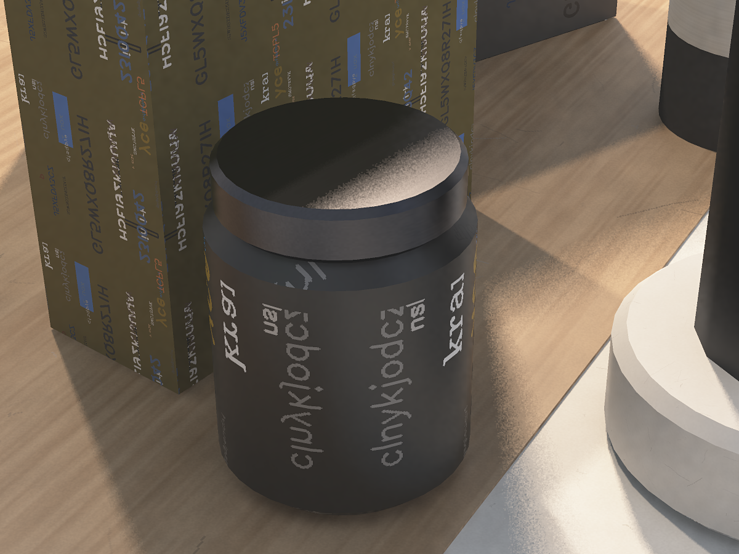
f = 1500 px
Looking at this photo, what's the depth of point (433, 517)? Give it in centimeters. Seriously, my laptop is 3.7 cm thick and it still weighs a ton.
40.8

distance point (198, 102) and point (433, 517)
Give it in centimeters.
13.1

